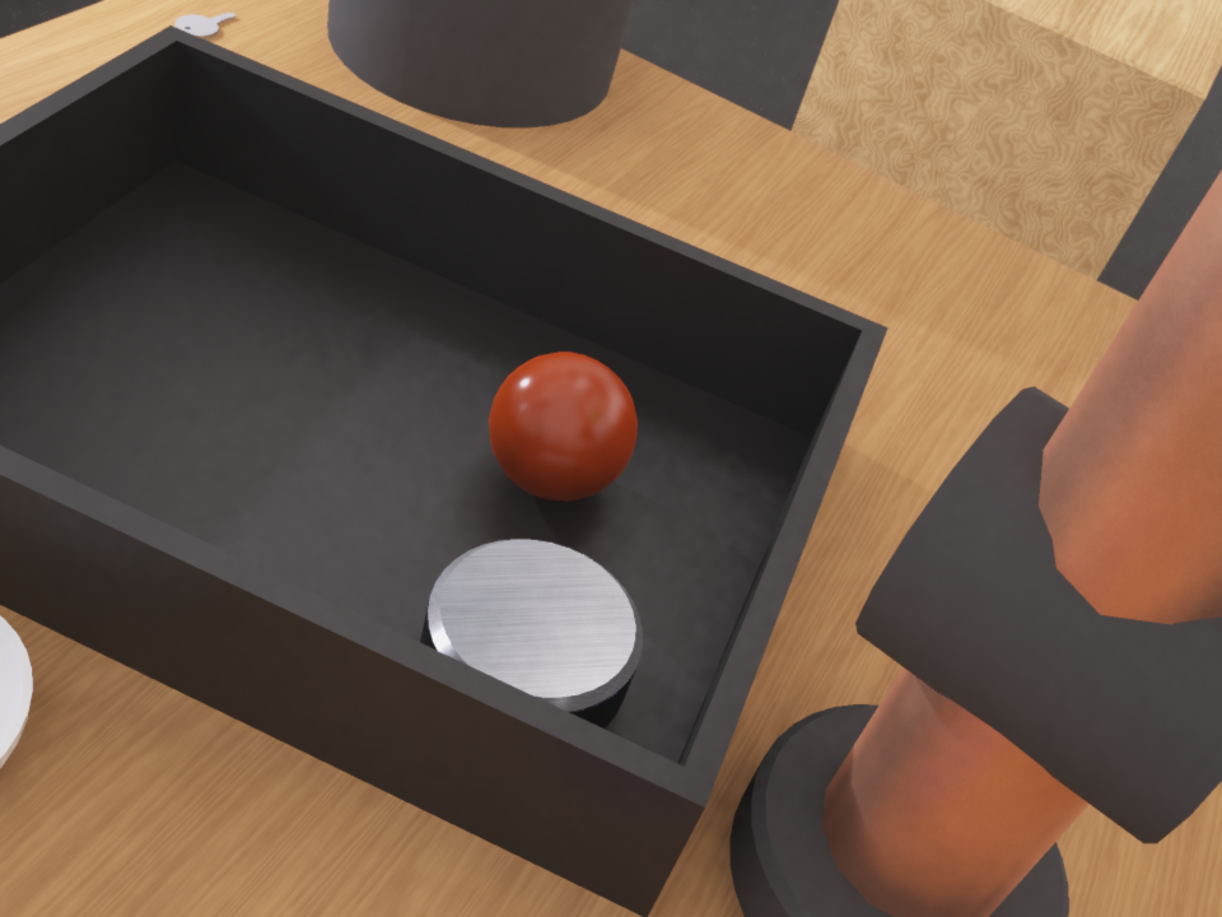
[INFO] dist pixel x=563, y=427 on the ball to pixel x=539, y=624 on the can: 9.4 centimetres
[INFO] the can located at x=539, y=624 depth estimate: 50.8 centimetres
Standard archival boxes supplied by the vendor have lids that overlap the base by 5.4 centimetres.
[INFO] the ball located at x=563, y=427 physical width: 6.5 centimetres
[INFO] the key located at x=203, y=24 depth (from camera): 83.6 centimetres
